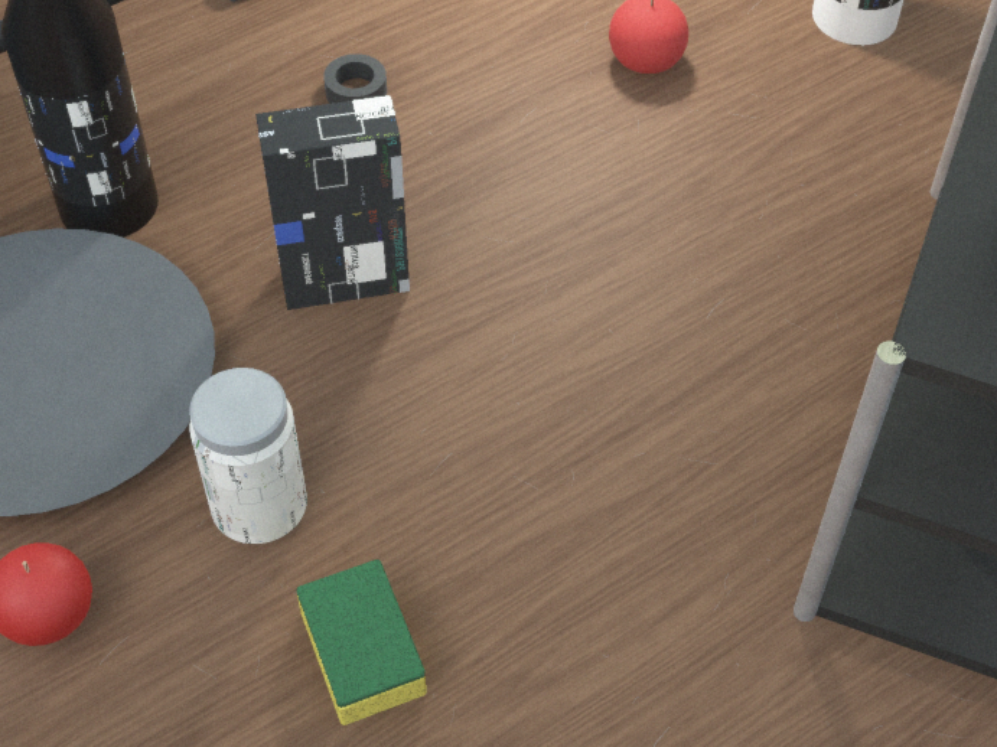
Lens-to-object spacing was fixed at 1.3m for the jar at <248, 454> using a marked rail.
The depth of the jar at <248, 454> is 1.3m.
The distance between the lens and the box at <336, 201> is 1.466m.
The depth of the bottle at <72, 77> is 1.442m.
